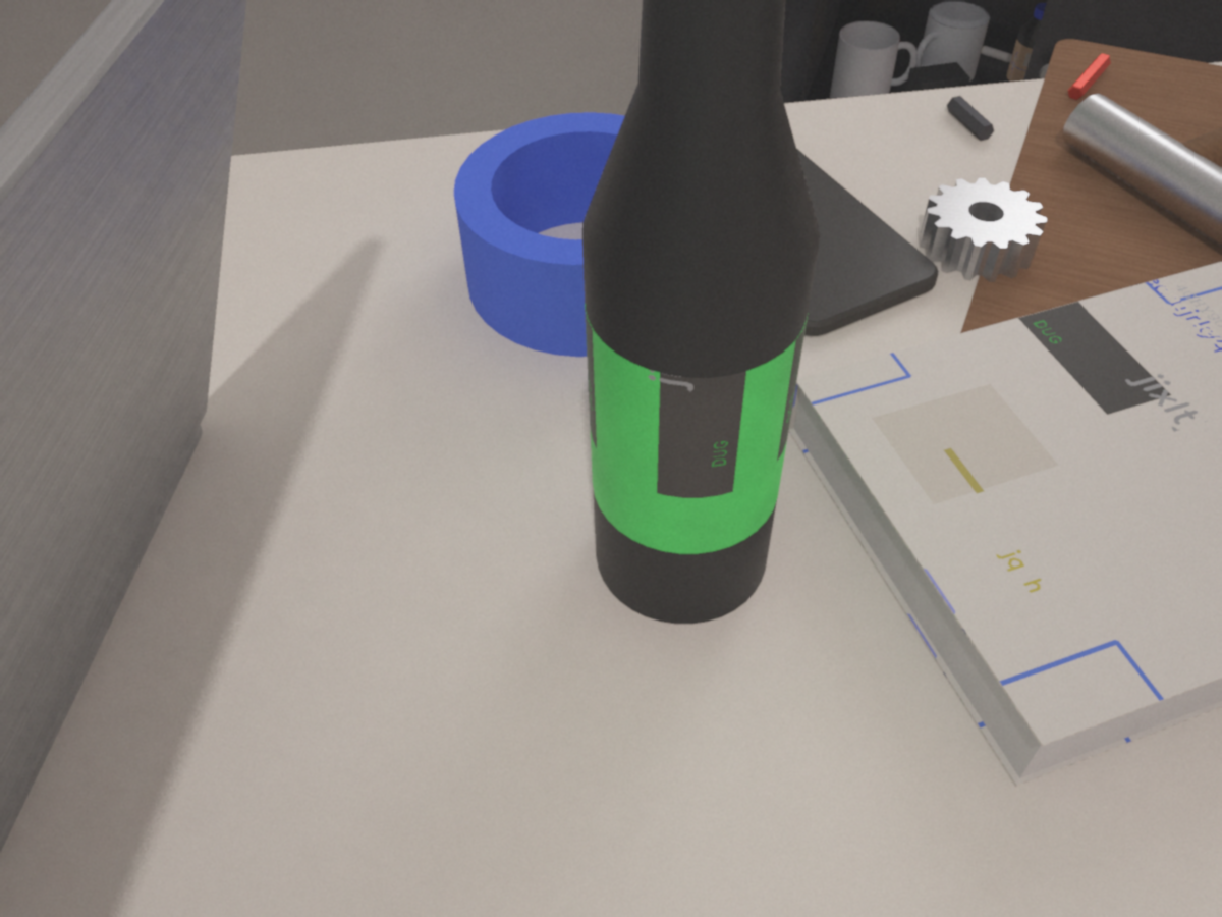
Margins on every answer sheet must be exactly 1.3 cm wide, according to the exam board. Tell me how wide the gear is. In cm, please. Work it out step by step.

Distance from the camera ~ 46.4 cm
Endpoints: (926, 210), (1036, 248)
Span in the image = sqrt((1036 - 926)**2 + (248 - 210)**2) = 116 px
Focal length ~ 1060 px
Actual span = distance from the camera * span in the image / focal length = 46.4 * 116 / 1060 = 5.1 cm
